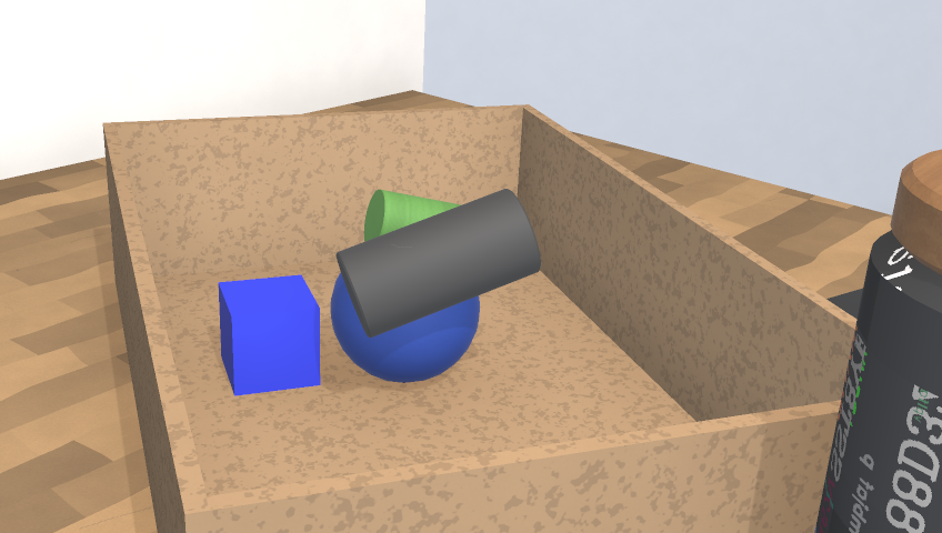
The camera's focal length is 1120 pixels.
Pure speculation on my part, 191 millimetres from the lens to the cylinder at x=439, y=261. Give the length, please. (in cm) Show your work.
Depth: about 37.4 cm
Edges: (349, 296), (530, 225)
Span in pixels = sqrt((530 - 349)^2 + (296 - 225)^2) = 194 px
Actual span = depth * span in pixels / focal length = 37.4 * 194 / 1120 = 6.5 cm
